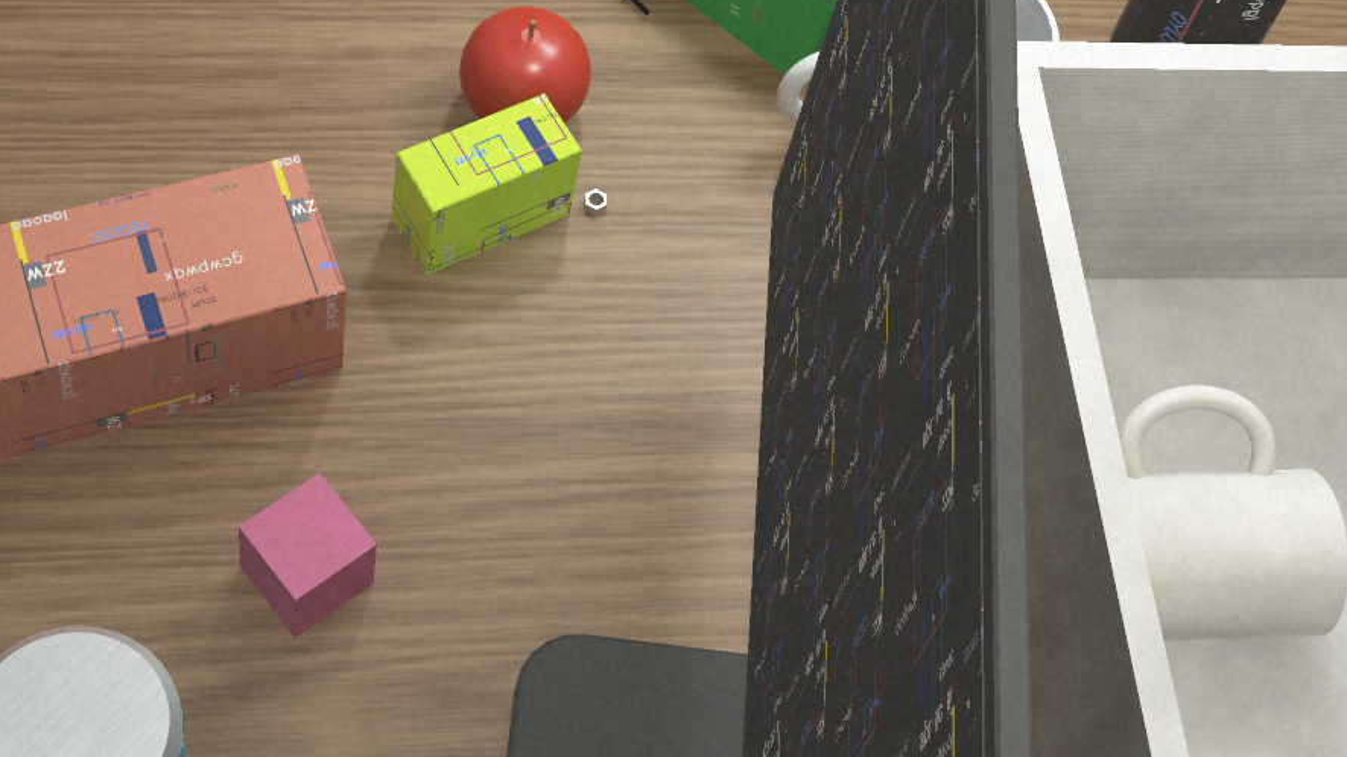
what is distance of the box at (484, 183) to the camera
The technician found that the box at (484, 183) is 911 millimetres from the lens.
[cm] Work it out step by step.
Distance from the camera ~ 91.1 cm, as given
Answer: 91.1 cm
